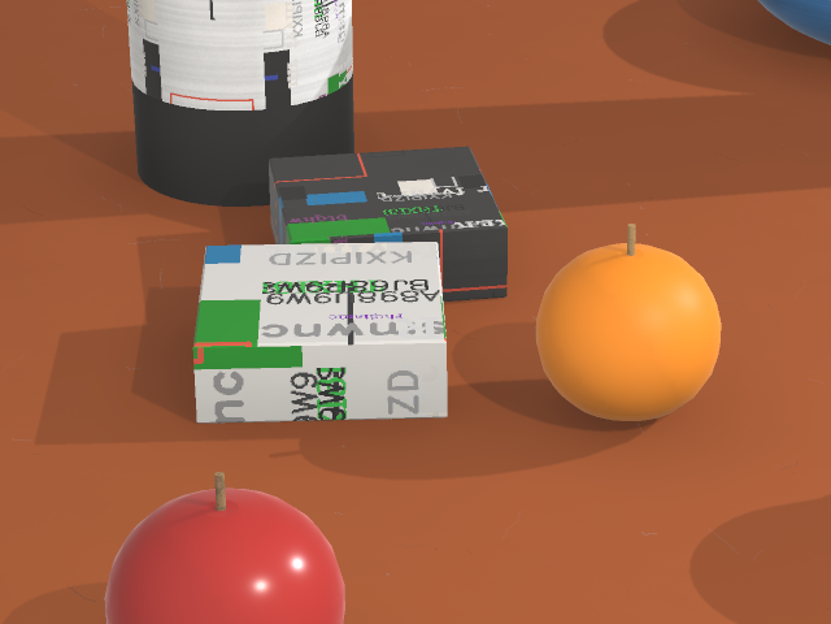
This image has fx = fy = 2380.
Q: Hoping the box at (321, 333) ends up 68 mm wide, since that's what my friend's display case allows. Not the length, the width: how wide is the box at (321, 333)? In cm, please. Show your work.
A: Distance from the camera: about 76.7 cm
Opposite edges: (195, 334), (445, 329)
Size in the image = sqrt((445 - 195)^2 + (334 - 329)^2) = 250 px
Actual size = distance from the camera * size in the image / focal length = 76.7 * 250 / 2380 = 8.1 cm
